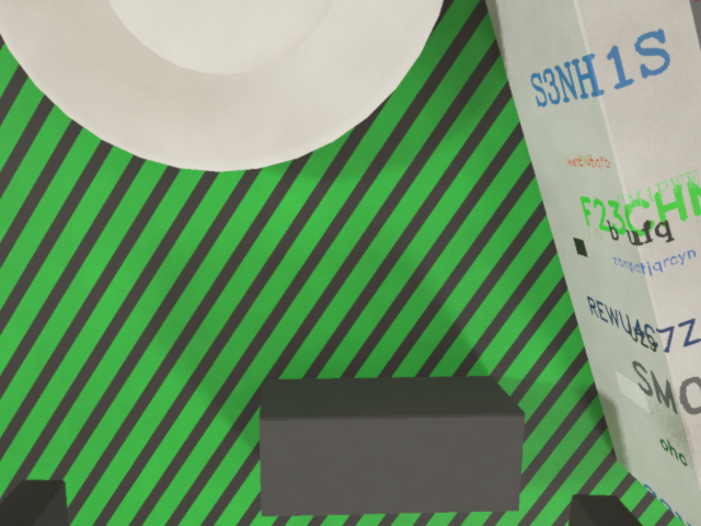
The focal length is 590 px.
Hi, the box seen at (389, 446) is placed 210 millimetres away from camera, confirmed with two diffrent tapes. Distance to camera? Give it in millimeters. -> 210
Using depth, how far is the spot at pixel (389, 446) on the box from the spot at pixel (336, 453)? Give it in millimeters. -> 19
